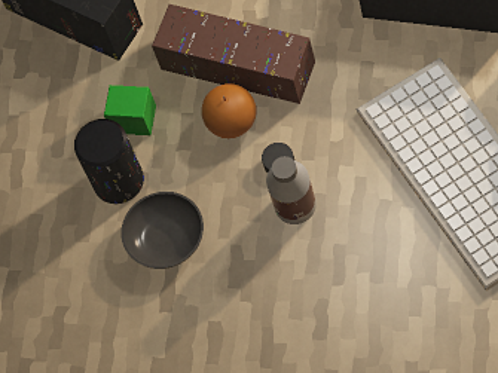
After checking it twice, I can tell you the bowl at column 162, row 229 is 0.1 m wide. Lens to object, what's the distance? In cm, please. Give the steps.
Actual size = 10.0 cm, as given
Opposite edges: (122, 230), (202, 230)
Size in pixels = 202 - 122 = 80 px
Focal length ≈ 2150 px
Distance = focal length * actual size / size in pixels = 2150 * 10.0 / 80 = 268.8 cm
